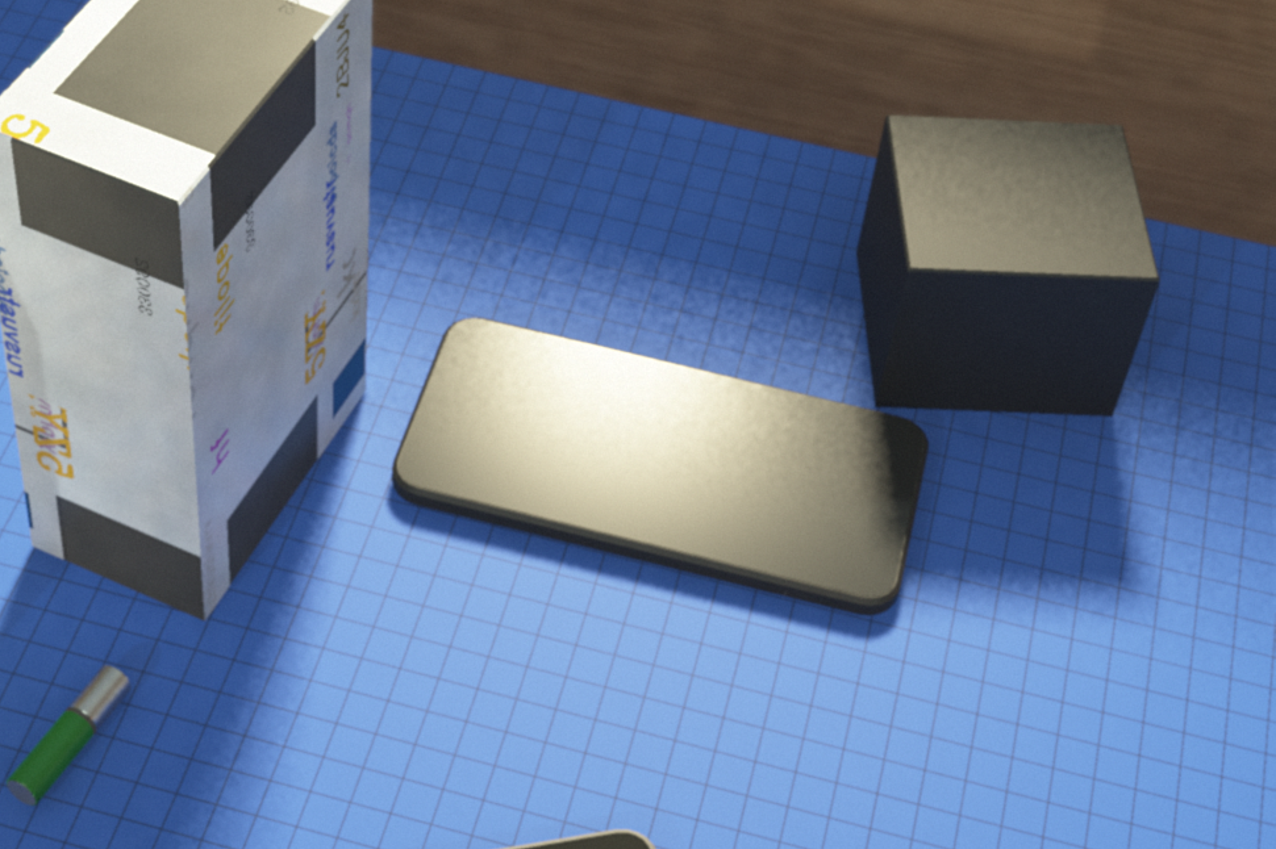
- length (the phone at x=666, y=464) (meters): 0.156
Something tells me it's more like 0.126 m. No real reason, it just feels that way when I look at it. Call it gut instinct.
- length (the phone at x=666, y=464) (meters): 0.156
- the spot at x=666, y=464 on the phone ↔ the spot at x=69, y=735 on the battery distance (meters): 0.199
